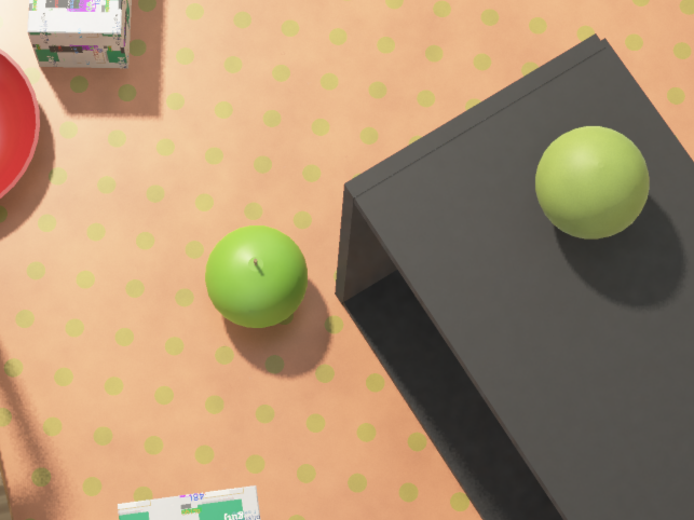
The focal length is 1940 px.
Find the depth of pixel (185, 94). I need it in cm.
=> About 147.7 centimeters from the camera.
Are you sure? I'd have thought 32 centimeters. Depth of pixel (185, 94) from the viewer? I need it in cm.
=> The depth is 147.7 centimeters.
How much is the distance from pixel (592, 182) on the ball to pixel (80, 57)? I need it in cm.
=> The distance is about 49.8 centimeters.
